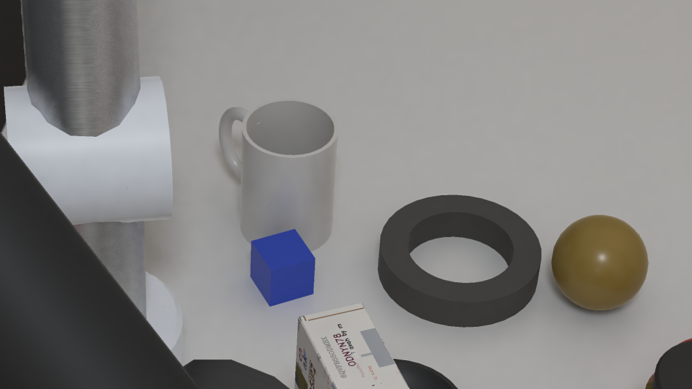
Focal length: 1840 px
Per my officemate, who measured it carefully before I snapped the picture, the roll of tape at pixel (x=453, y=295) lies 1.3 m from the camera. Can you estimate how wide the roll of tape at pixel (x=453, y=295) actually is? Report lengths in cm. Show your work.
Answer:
Distance from the camera ≈ 130.0 cm (from the question)
Opposite edges: (379, 252), (538, 269)
Size in pixels = √((538 - 379)² + (269 - 252)²) = 160 px
Physical size = distance from the camera · size in pixels / focal length = 130.0 · 160 / 1840 = 11.3 cm
